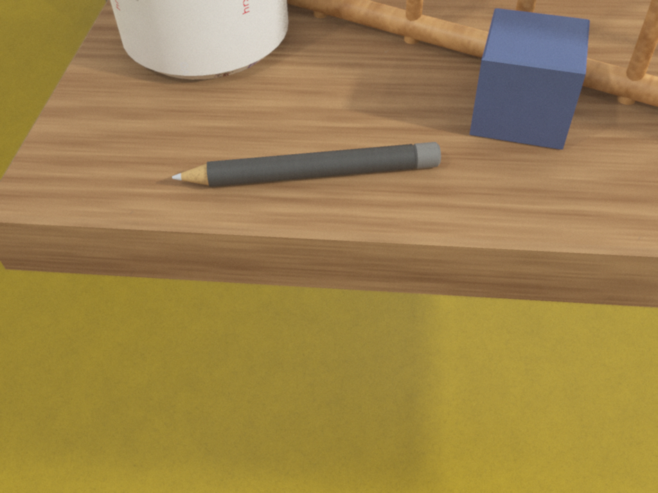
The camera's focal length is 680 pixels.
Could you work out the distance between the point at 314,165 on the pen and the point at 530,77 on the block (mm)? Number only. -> 77
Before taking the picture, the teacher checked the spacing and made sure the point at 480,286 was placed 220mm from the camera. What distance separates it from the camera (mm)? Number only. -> 220
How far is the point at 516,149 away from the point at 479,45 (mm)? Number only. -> 52
